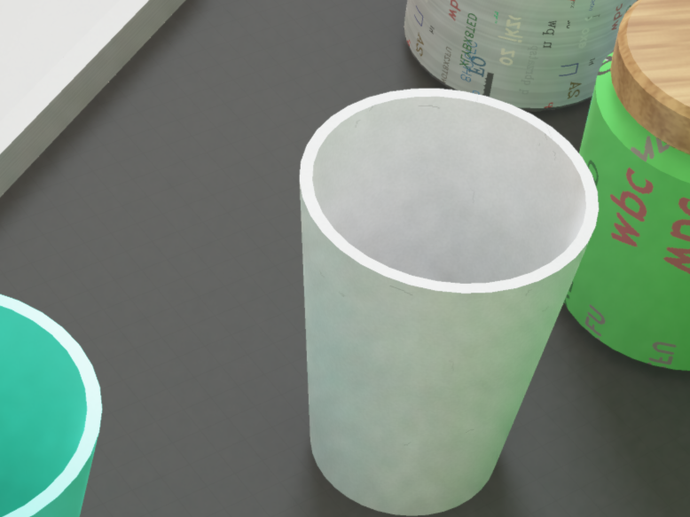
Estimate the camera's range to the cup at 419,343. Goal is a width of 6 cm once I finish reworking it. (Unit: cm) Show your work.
Real size: about 6.5 cm
Opposite edges: (305, 306), (566, 296)
Apparent size = sqrt((566 - 305)^2 + (306 - 296)^2) = 261 px
Focal length: about 2120 px
Depth = focal length * real size / apparent size = 2120 * 6.5 / 261 = 52.8 cm
